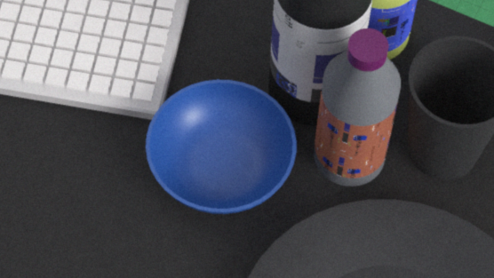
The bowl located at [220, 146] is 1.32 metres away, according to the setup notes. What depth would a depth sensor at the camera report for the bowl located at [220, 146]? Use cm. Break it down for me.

Distance ~ 132.0 cm (from the question)
Answer: 132.0 cm
